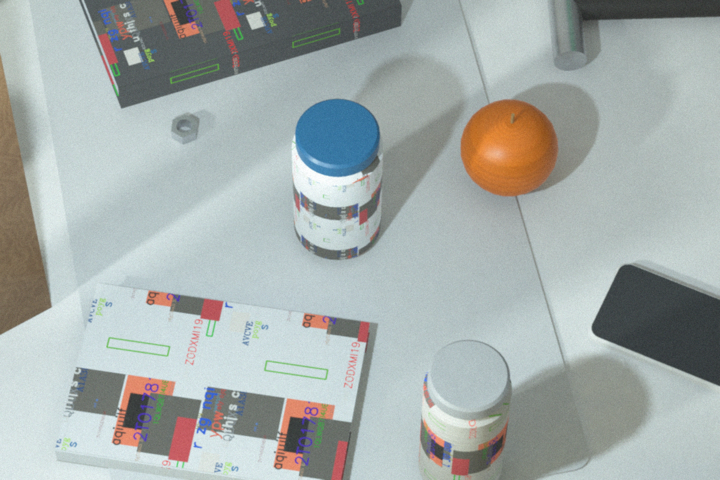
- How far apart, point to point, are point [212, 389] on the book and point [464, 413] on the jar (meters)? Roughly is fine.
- Roughly 0.2 m in a straight line.
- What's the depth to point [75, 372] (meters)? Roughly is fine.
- Roughly 1.7 m from the viewpoint.
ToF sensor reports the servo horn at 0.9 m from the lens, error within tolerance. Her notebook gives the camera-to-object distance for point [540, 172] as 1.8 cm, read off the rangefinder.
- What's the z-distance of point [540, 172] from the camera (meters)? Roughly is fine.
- It looks closer to 1.8 m, so I'd double-check that 1.8 cm.
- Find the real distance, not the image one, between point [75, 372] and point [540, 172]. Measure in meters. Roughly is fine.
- Around 0.4 m, point to point.
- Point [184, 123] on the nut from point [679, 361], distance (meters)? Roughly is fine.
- It's about 0.4 m.
